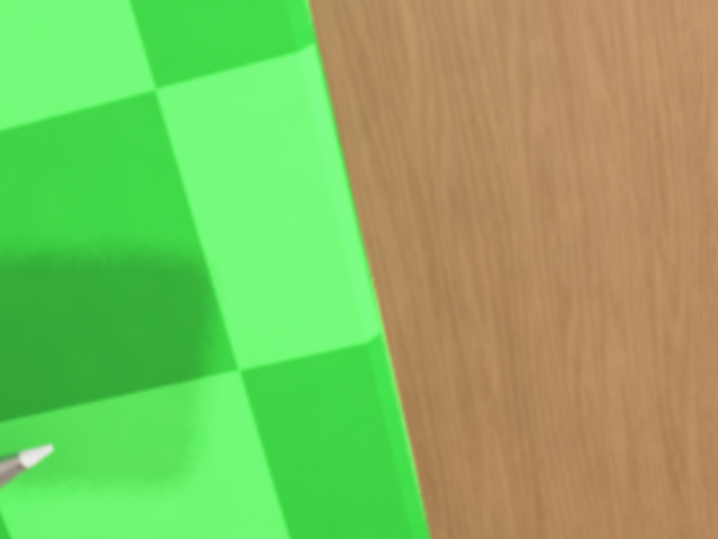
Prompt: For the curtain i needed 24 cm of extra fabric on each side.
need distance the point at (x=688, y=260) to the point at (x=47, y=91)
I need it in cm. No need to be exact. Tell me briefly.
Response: Looks like 102 cm.

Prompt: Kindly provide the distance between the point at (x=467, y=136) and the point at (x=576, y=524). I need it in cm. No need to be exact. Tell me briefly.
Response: 42 cm

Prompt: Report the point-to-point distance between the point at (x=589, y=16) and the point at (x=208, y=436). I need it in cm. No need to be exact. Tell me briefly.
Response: Around 90 cm.

